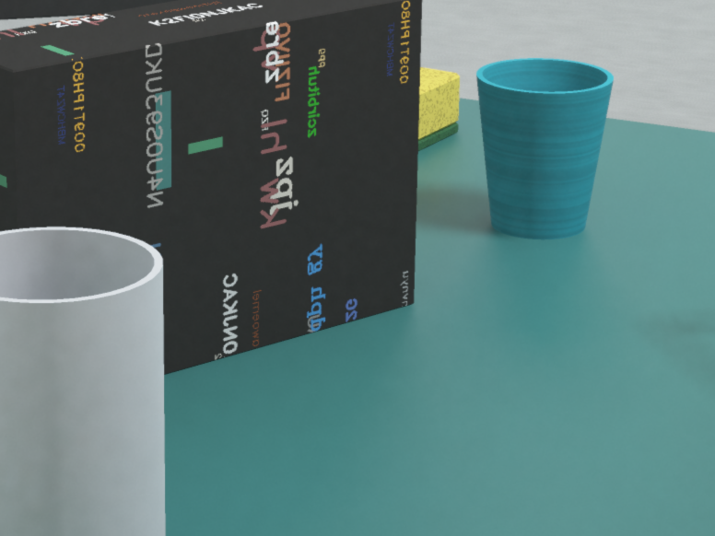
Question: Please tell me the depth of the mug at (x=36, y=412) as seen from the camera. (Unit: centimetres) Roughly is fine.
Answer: 83 centimeters

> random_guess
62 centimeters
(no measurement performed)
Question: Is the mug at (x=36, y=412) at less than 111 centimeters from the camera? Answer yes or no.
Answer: Yes

